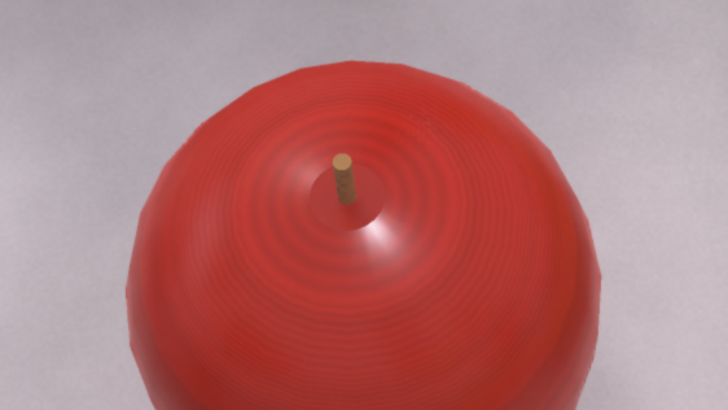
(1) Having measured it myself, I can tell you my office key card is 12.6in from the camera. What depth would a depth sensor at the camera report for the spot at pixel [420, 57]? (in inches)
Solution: The spot at pixel [420, 57] sits about 12.5in away.
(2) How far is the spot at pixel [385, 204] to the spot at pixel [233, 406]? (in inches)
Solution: Roughly 1.4in.
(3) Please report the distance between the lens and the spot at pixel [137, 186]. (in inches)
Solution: It's roughly 12.2in from the lens.
